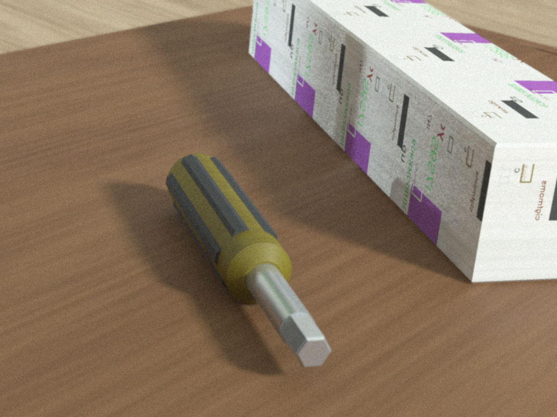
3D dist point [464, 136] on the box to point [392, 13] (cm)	11
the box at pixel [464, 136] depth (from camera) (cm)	30
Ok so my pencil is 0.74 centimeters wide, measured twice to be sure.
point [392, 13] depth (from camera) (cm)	40
